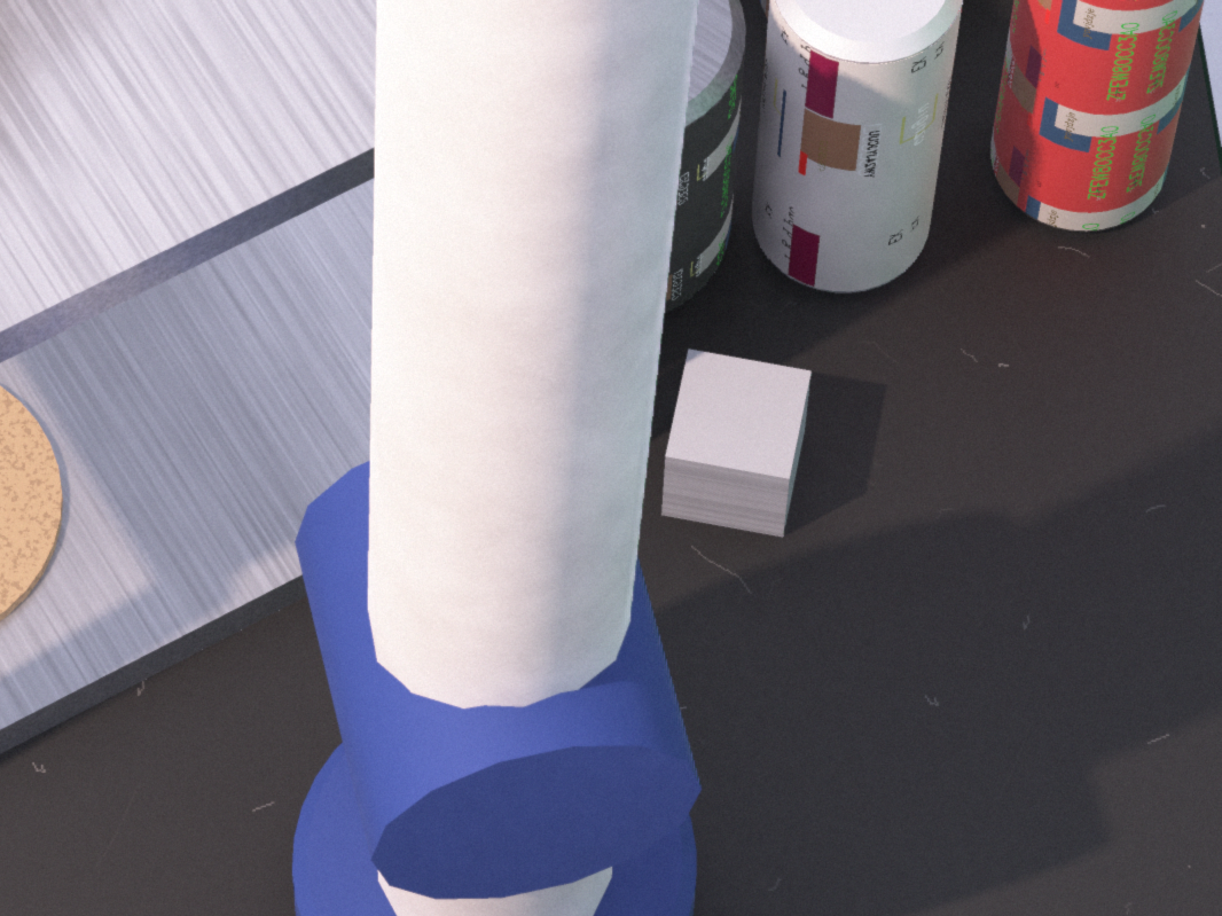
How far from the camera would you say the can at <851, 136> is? 4.9 feet
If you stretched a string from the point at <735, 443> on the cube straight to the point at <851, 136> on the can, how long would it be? 0.3 feet
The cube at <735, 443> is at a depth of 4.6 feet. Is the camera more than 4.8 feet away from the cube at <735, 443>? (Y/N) N
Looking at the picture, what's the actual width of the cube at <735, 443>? 0.1 feet
